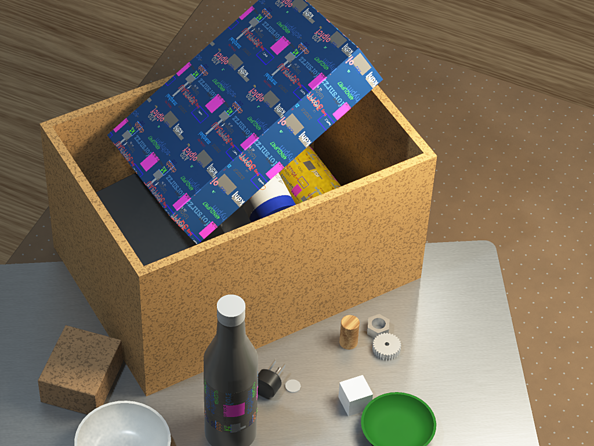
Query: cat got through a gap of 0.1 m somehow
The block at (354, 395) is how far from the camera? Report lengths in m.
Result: Somewhere near 2 m.
